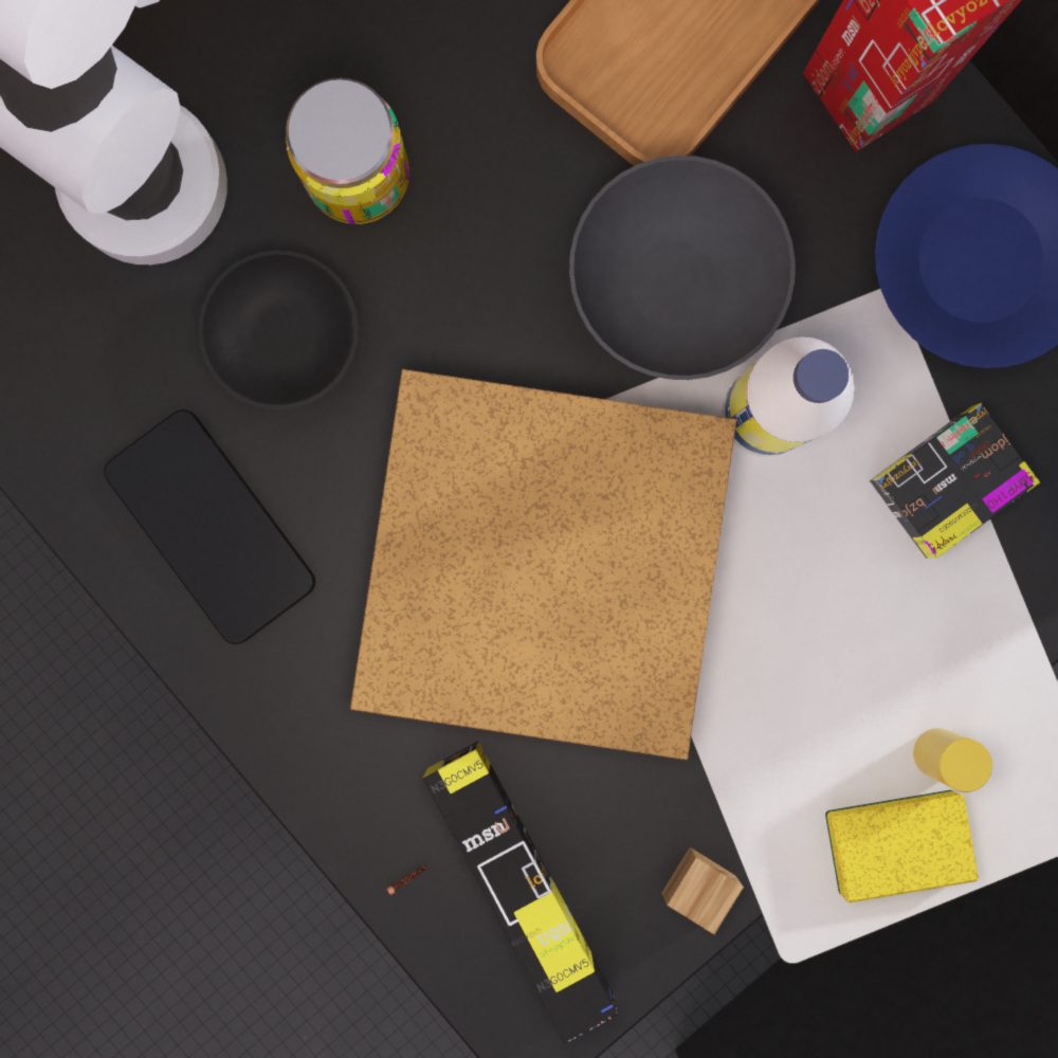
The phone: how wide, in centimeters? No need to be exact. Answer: Width-wise, the phone comes in at 8 cm.
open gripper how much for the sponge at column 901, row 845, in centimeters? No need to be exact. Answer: For the sponge at column 901, row 845, the width is 6 cm.
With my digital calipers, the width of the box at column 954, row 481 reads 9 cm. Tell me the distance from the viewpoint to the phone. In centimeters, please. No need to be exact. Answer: The camera depth at the phone is 96 cm.
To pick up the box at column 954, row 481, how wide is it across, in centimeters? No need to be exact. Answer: Width-wise, the box at column 954, row 481 comes in at 9 cm.
